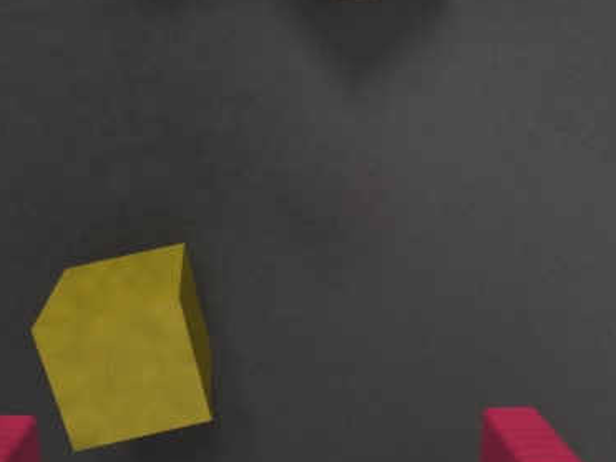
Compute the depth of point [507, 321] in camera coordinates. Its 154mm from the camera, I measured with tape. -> 154mm
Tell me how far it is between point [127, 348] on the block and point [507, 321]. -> 95mm
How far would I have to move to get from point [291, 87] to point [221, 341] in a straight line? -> 63mm
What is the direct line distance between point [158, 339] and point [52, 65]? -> 59mm
